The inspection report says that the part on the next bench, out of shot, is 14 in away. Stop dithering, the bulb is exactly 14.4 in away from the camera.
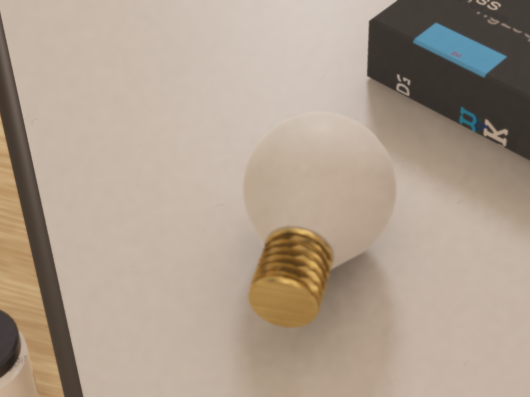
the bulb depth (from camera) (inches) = 14.4
